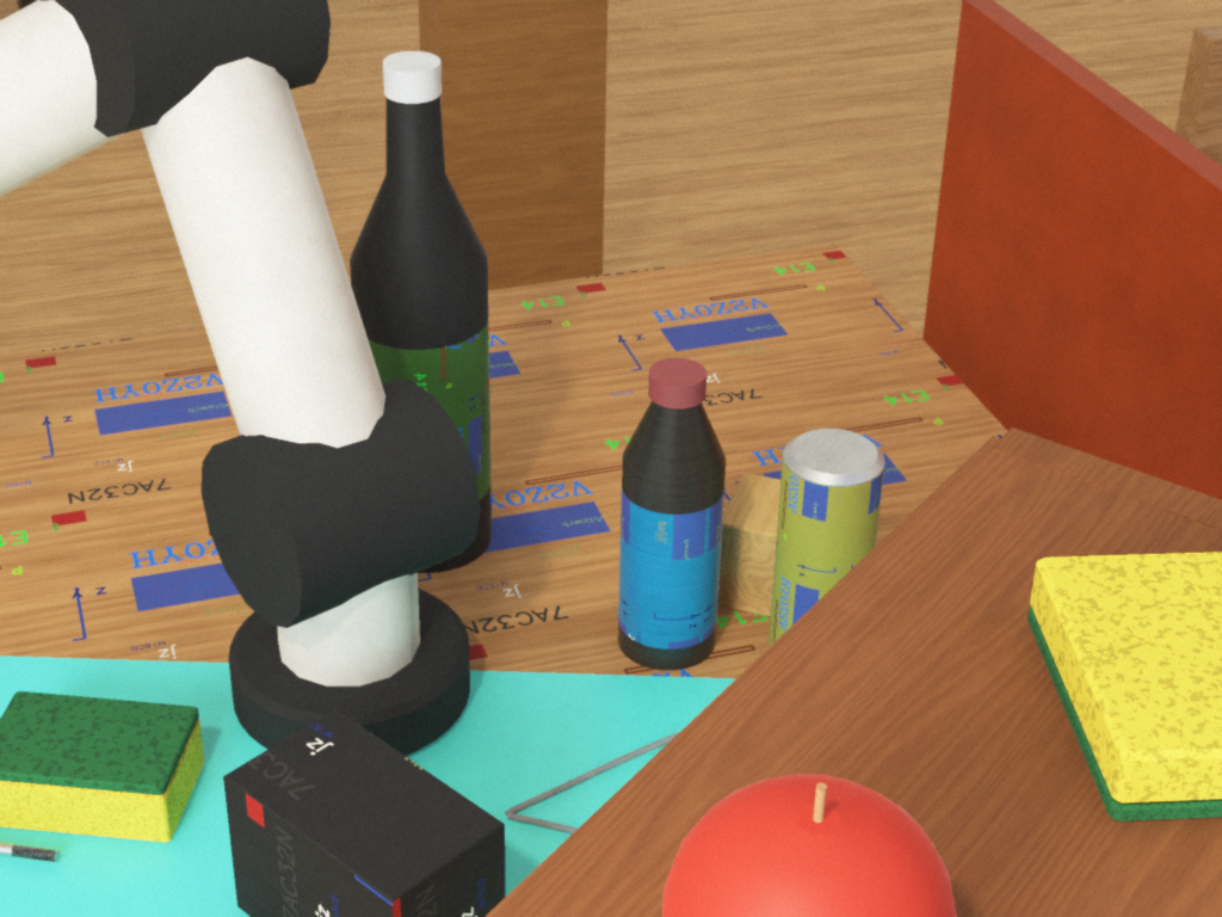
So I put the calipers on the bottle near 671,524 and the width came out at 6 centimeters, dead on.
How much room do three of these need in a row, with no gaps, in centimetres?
18 centimeters
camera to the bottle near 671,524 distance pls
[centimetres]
118.5 centimeters
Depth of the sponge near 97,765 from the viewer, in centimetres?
109.5 centimeters
